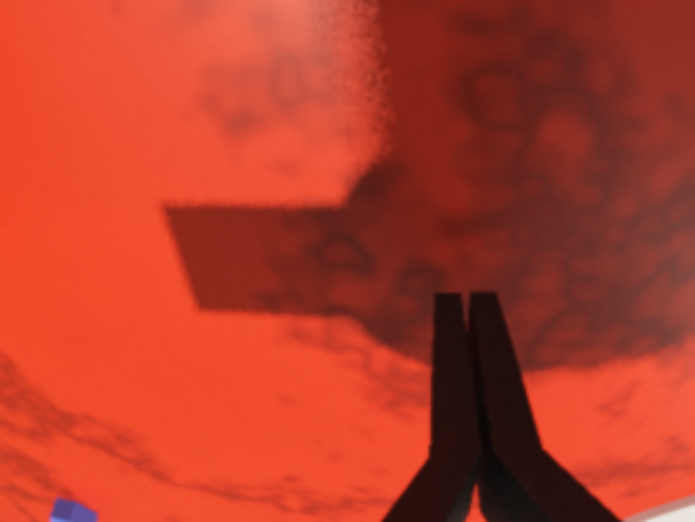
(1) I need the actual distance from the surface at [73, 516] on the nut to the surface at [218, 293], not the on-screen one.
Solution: Around 6.7 inches.
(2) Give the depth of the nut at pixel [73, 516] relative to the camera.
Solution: Around 8.1 inches.
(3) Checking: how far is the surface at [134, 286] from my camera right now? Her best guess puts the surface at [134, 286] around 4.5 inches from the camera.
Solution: Around 4.2 inches.
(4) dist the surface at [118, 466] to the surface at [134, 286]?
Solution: Around 3.9 inches.
